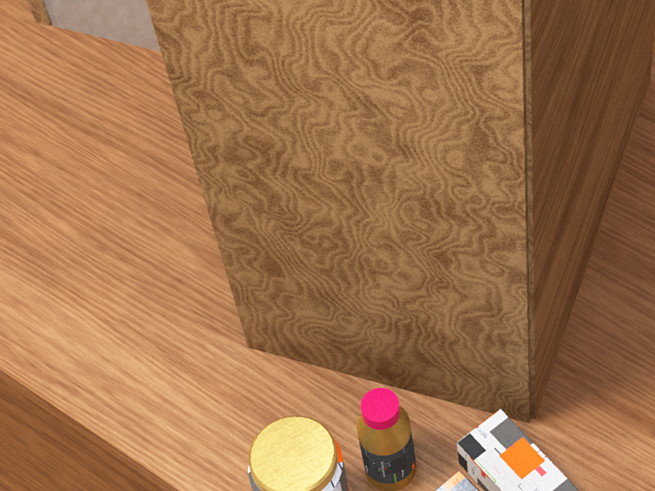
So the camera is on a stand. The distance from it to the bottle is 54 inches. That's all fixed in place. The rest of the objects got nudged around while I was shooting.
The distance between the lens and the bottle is 54 inches.
